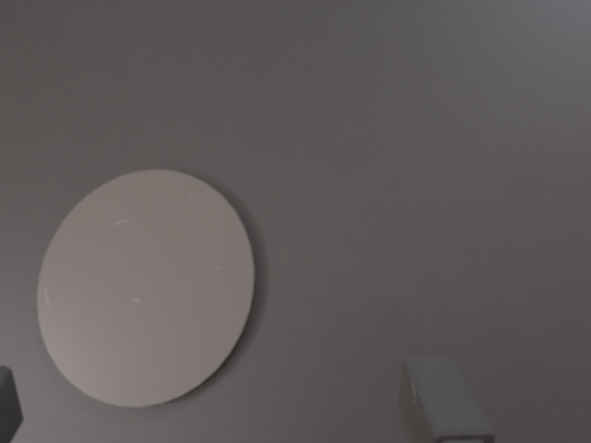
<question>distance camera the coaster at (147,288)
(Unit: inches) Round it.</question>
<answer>8</answer>
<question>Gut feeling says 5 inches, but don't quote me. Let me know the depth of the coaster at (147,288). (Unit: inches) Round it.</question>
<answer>8</answer>
